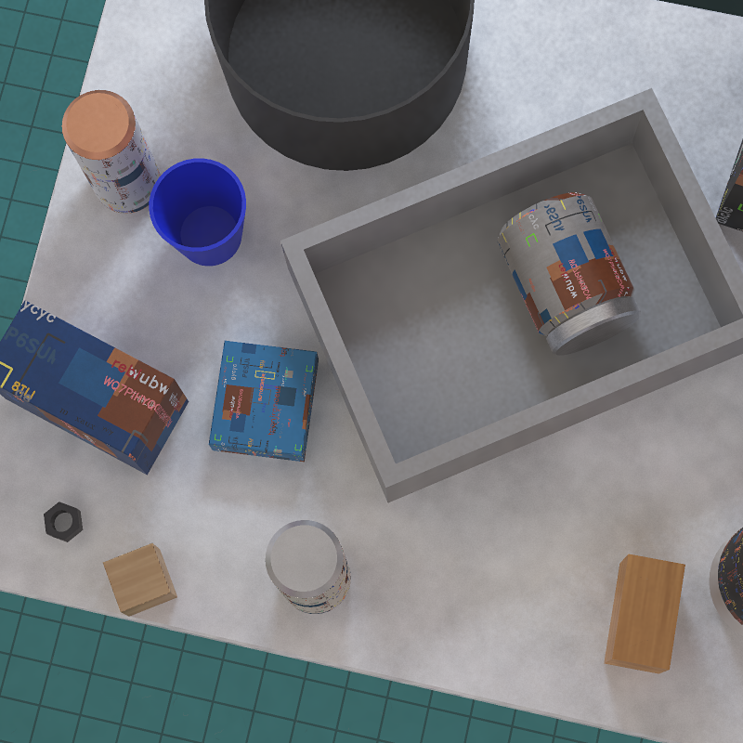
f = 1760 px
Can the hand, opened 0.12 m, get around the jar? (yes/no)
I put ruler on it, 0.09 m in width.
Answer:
yes
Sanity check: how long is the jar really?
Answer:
0.13 m
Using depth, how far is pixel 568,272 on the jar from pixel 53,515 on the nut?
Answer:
0.5 m
